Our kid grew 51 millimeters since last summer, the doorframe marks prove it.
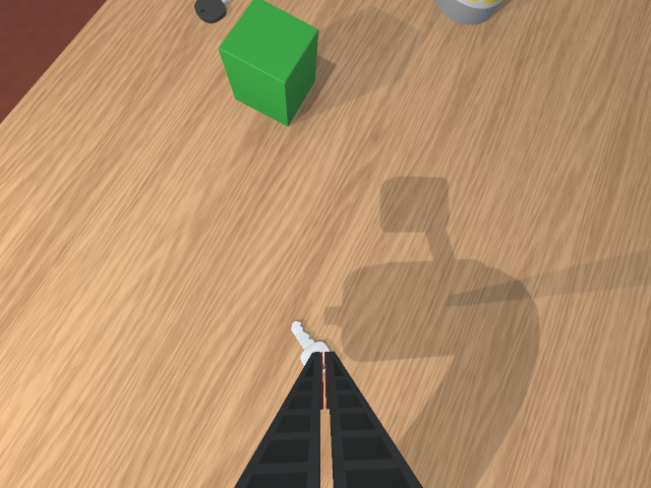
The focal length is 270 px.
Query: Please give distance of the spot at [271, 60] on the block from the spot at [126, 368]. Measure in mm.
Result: 223 millimeters
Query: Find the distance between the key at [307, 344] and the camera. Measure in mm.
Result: 189 millimeters
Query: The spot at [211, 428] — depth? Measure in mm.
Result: 178 millimeters
